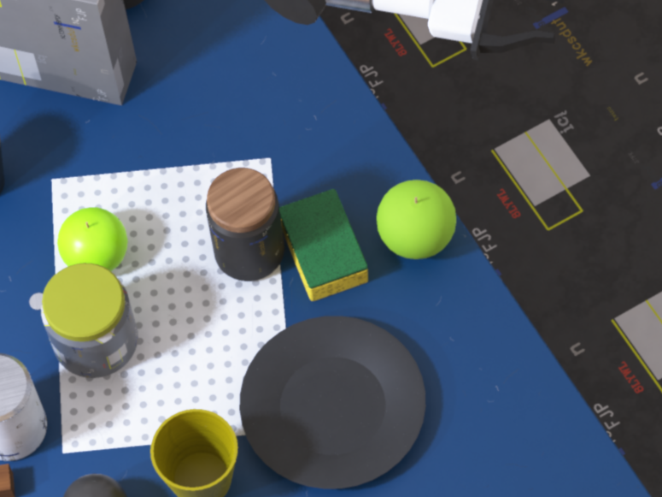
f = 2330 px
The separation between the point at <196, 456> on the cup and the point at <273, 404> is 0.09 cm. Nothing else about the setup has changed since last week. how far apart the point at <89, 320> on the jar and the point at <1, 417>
Around 0.13 m.
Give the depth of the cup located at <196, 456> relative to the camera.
Around 2.35 m.
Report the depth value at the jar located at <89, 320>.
Around 2.31 m.
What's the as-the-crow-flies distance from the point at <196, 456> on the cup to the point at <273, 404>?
That 0.09 cm doesn't fit this picture. I'd estimate 0.09 m.
